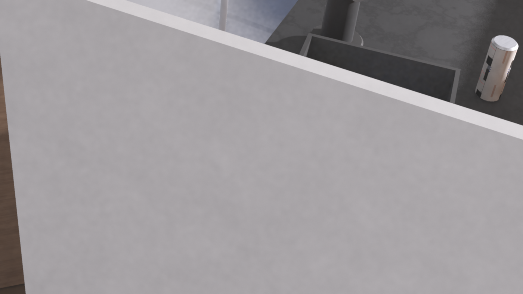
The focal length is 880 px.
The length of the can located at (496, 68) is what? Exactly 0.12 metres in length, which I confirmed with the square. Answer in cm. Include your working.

Physical size = 12.0 cm (your figure)
There's nothing to calculate: the length is 12.0 cm.
